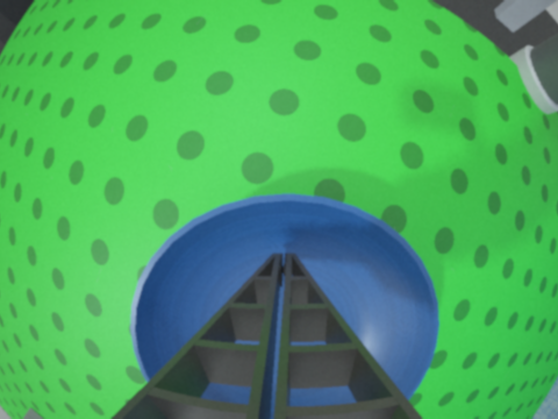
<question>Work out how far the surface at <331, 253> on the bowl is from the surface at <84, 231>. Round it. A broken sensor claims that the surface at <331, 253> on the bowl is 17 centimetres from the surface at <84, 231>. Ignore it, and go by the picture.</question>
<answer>18 centimetres</answer>
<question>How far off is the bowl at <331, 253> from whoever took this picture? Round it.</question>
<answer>14 centimetres</answer>
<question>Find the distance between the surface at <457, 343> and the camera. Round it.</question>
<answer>15 centimetres</answer>
